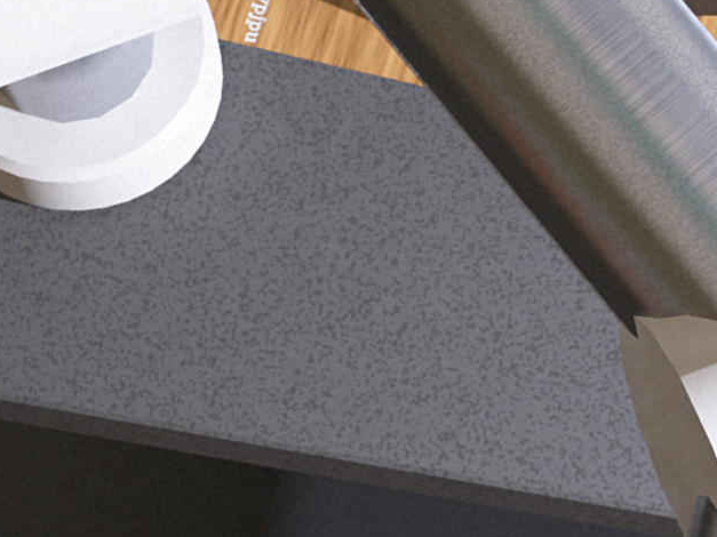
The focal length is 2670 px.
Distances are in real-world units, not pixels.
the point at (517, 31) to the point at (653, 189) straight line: 53 millimetres.
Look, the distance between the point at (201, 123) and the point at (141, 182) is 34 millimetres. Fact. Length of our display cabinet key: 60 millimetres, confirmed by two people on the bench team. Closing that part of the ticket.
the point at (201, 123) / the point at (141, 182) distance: 34 millimetres.
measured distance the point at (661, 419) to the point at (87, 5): 338 millimetres.
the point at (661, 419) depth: 707 millimetres.
